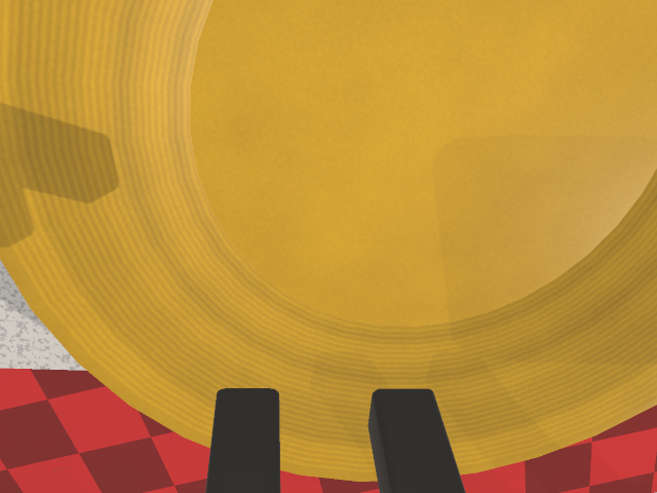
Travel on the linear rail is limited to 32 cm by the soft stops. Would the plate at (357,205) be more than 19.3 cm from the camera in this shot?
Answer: No
